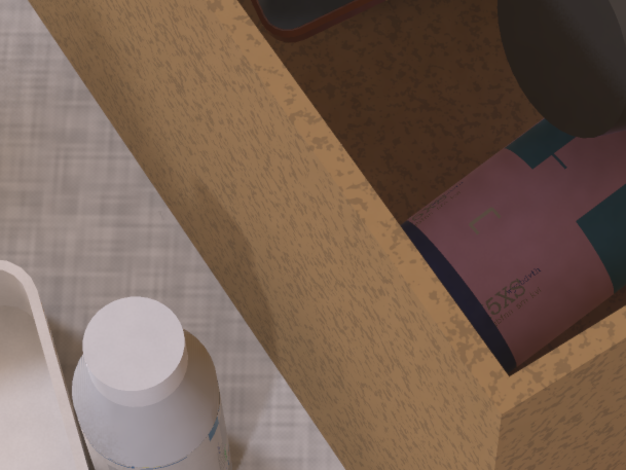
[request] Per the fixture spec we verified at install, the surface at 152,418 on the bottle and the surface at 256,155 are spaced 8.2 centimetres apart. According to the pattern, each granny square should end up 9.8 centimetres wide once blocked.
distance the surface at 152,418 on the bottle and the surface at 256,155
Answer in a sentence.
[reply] It comes to 8.2 centimetres.
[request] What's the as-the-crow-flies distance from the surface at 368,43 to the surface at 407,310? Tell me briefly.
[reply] Straight line: 24.3 centimetres.
